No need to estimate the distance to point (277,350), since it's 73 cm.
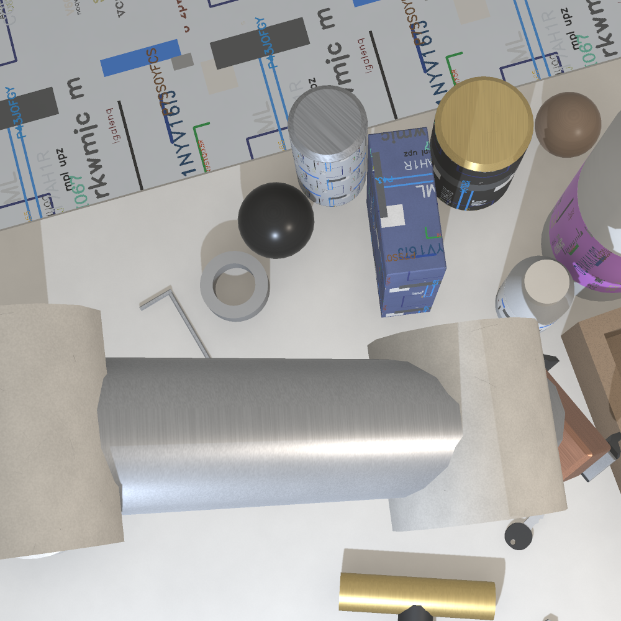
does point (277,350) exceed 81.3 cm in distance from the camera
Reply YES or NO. NO.
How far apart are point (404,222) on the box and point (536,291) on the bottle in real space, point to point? 10 cm.
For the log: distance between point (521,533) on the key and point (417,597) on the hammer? 7.3 cm.
